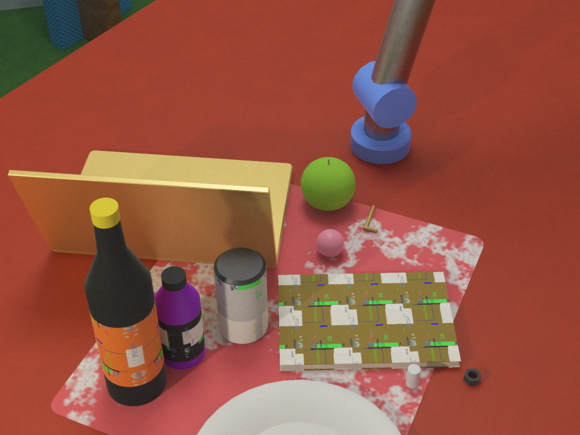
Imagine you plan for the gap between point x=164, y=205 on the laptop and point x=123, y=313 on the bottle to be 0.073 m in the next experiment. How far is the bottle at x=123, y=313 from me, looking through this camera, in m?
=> Around 1.047 m.
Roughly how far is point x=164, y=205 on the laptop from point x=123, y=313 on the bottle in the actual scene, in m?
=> Around 0.203 m.
